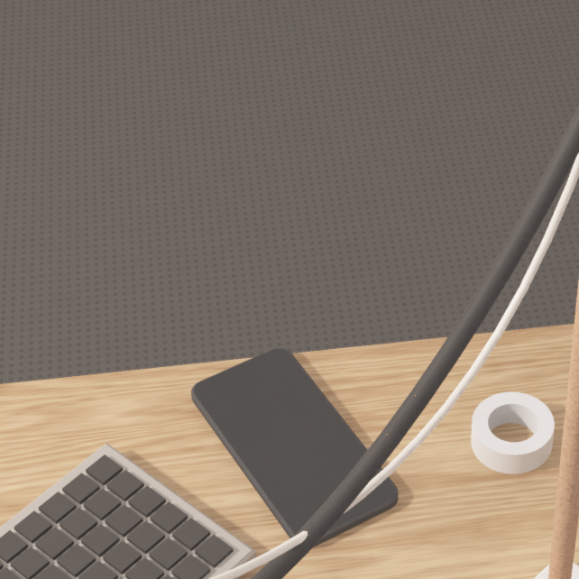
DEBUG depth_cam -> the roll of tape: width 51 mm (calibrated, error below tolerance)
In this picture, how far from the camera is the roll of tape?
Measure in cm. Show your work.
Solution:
True size = 5.1 cm, as given
Opposite edges: (472, 431), (553, 435)
Size in pixels = √((553 - 472)² + (435 - 431)²) = 81 px
Focal length ≈ 1680 px
Distance = focal length × true size / size in pixels = 1680 × 5.1 / 81 = 105.8 cm
